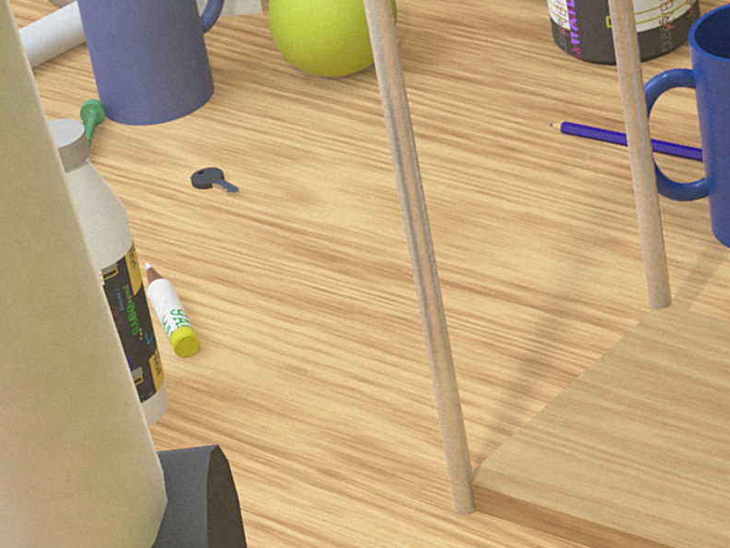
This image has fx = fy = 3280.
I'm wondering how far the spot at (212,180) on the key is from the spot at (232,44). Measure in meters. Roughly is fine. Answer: about 0.2 m
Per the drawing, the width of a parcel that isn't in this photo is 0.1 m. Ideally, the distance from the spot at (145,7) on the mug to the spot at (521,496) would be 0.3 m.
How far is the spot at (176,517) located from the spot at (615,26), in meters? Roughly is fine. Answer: about 0.4 m
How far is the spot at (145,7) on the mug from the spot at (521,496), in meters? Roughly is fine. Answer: about 0.5 m
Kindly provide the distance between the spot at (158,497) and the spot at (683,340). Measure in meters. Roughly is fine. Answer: about 0.4 m
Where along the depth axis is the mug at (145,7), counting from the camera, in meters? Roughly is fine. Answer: about 1.9 m
